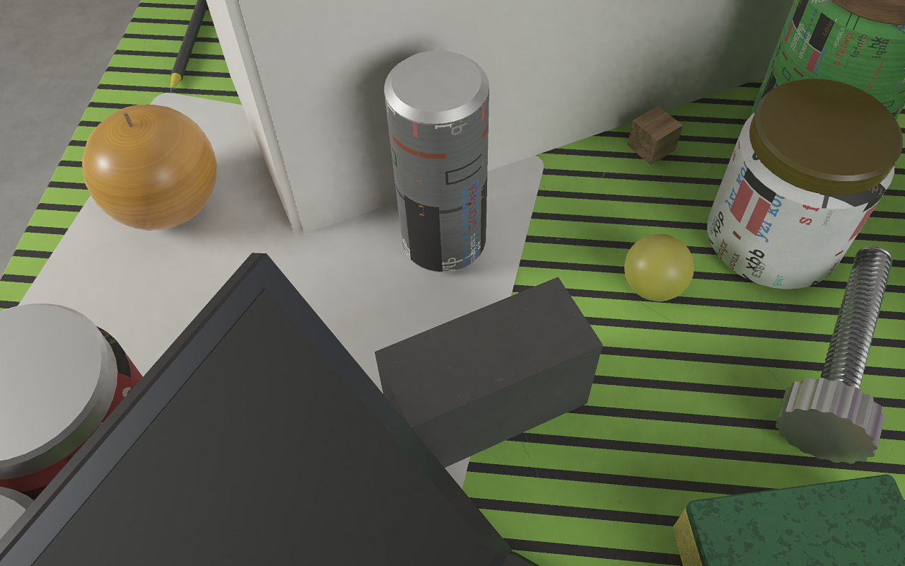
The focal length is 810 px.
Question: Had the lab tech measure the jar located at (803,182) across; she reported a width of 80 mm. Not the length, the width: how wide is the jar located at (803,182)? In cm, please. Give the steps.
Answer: Real span ≈ 8.0 cm (your figure)
So the width is 8.0 cm.
